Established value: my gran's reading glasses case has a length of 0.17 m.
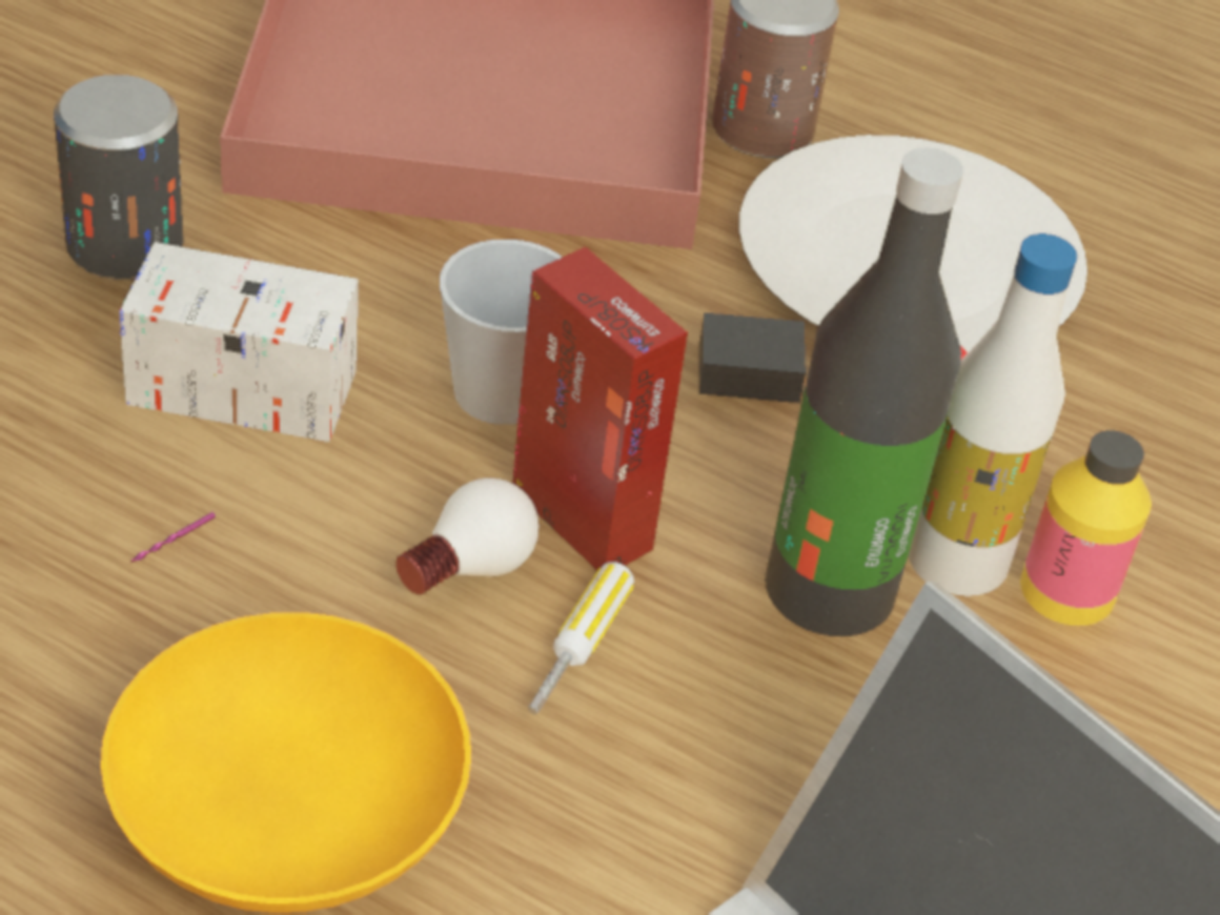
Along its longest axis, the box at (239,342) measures 0.14 m.
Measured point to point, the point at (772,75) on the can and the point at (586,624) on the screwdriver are 0.48 m apart.
